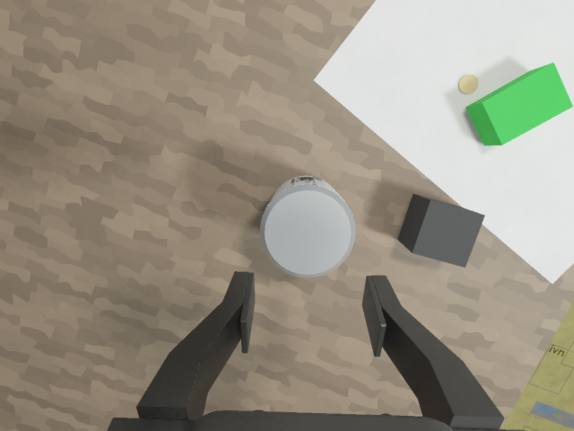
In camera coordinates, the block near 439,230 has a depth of 12.9 inches.
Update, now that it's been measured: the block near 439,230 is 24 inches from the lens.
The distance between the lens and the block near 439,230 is 24 inches.
